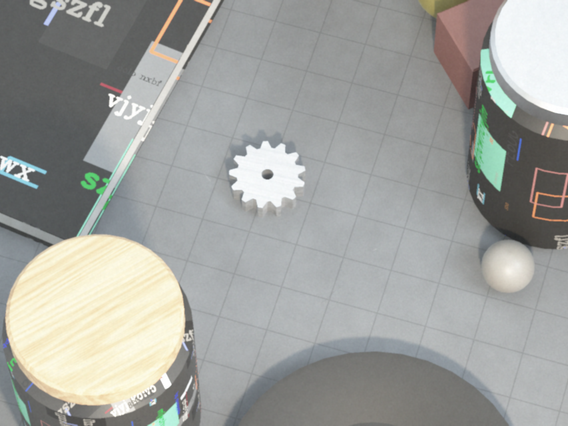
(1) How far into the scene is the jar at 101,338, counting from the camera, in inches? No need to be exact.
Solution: 43 inches
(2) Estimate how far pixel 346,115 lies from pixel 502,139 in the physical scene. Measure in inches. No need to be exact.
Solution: 5 inches
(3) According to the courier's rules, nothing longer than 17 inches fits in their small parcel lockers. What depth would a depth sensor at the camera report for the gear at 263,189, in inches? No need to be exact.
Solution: 49 inches
